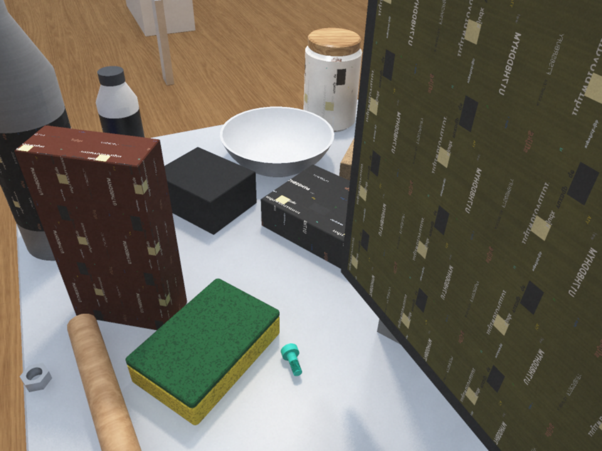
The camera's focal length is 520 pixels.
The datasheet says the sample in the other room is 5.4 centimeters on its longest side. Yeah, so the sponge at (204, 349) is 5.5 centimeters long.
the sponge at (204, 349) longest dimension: 5.5 centimeters
